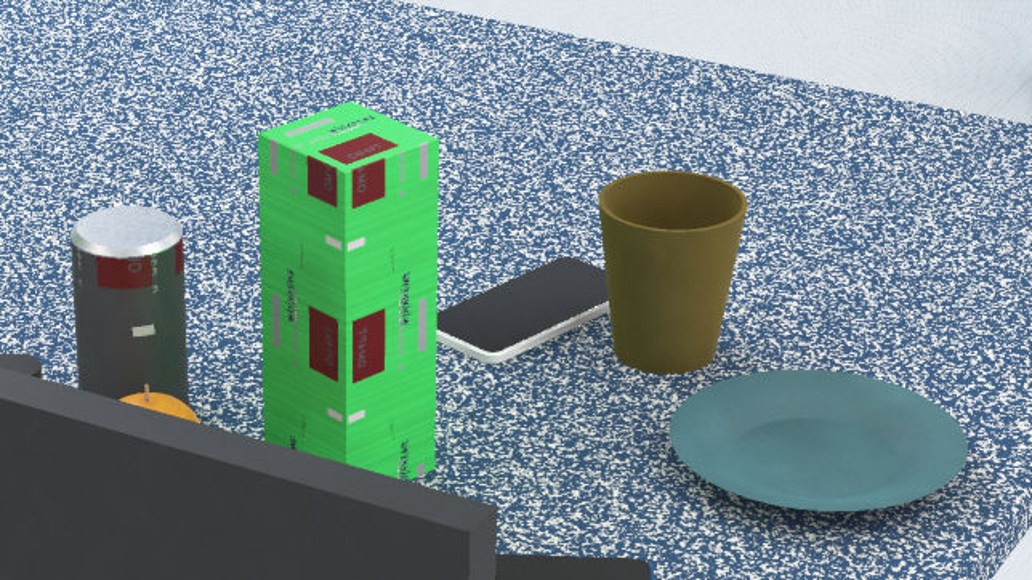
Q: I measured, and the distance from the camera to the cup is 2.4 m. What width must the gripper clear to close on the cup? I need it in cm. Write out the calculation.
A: Distance = 240.0 cm, as given
Edges: (606, 278), (735, 265)
Apparent size = sqrt((735 - 606)**2 + (278 - 265)**2) = 130 px
Focal length ~ 3020 px
Physical size = distance * apparent size / focal length = 240.0 * 130 / 3020 = 10.3 cm
